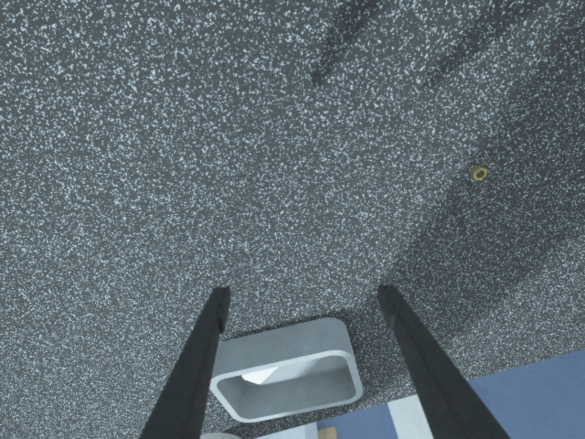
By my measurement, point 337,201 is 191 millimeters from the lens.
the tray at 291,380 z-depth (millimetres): 289
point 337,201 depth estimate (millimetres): 191
